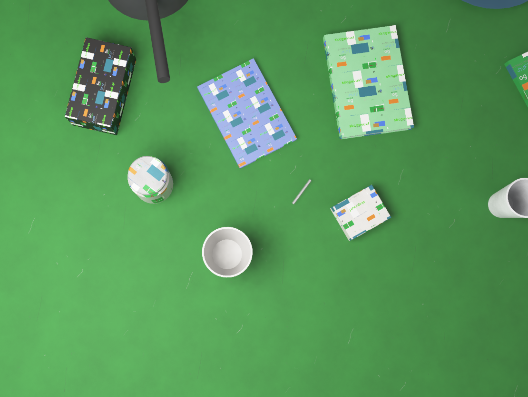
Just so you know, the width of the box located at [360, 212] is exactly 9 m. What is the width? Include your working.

9 m can't be right, so I'll go by the picture.
Depth ≈ 121.3 cm
Opposite edges: (339, 224), (381, 201)
Apparent size = √((381 − 339)² + (224 − 201)²) = 48 px
Focal length ≈ 650 px
Actual size = depth × apparent size / focal length = 121.3 × 48 / 650 = 9.0 cm
